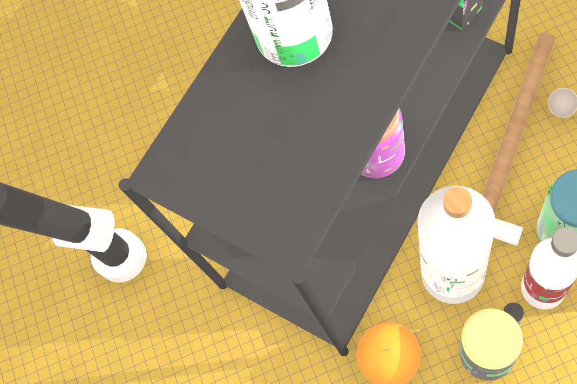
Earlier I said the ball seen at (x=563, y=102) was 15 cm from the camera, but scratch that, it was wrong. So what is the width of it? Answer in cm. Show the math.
Distance from the camera ≈ 124.8 cm
Opposite edges: (552, 92), (573, 113)
Span in pixels = √((573 − 552)² + (113 − 92)²) = 30 px
Focal length ≈ 880 px
True span = distance from the camera × span in pixels / focal length = 124.8 × 30 / 880 = 4.3 cm
